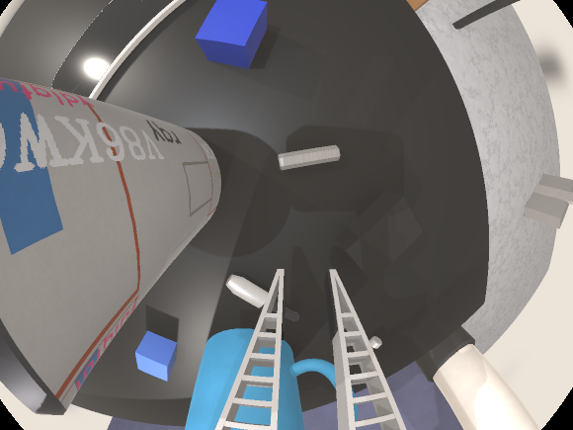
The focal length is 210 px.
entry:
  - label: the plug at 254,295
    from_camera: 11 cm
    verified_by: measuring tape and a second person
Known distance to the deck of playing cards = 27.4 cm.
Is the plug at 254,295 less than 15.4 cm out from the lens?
Yes
